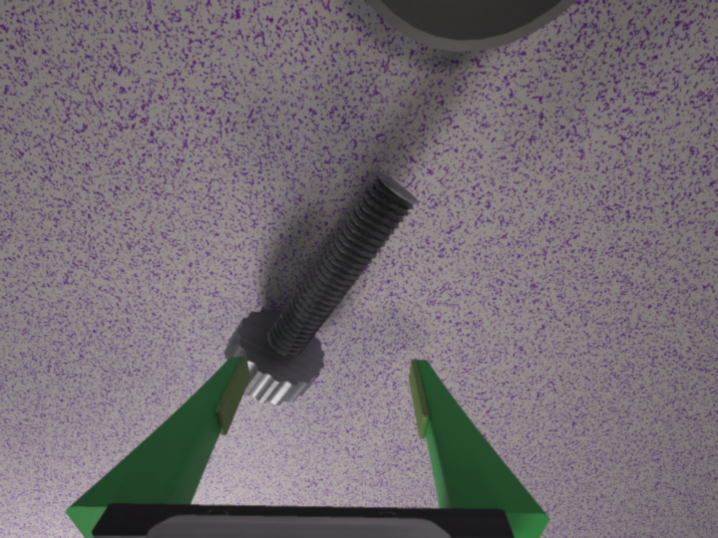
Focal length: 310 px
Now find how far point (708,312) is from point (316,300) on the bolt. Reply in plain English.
About 21cm, straight-line.
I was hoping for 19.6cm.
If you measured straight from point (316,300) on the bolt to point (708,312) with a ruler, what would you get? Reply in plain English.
I'd say 21cm.
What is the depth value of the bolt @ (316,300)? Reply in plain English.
The depth is 13.6cm.
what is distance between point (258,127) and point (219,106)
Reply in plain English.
Close to 1.8cm.
